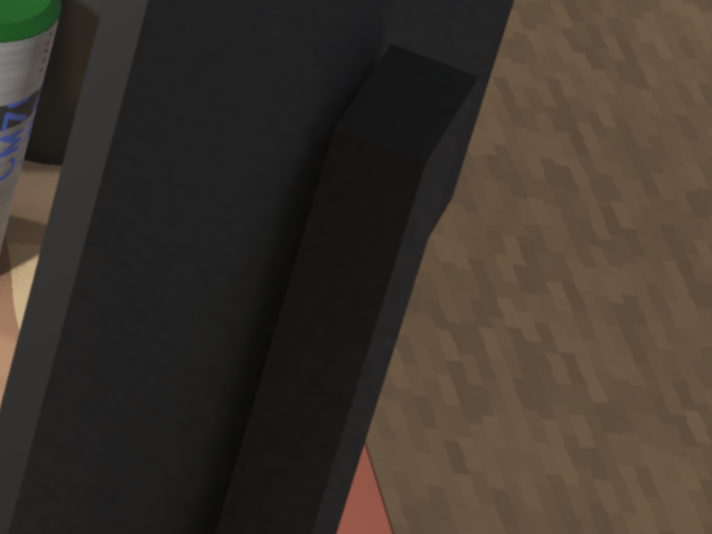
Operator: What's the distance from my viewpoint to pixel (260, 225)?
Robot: 103.8cm.
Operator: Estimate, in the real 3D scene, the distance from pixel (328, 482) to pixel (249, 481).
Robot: 2.1cm.
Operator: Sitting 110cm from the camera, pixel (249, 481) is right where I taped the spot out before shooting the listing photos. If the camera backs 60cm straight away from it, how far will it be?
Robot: 170cm.
